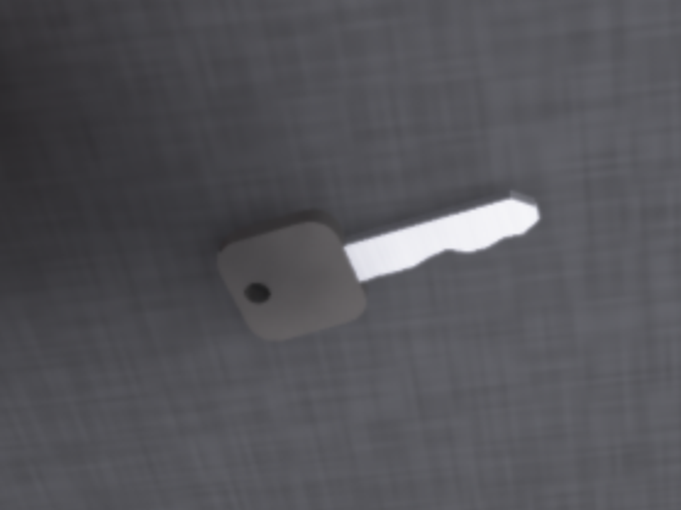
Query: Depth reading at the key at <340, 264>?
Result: 184 millimetres
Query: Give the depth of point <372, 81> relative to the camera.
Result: 171 millimetres
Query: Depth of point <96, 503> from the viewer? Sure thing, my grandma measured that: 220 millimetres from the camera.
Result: 220 millimetres
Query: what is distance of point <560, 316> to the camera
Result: 190 millimetres
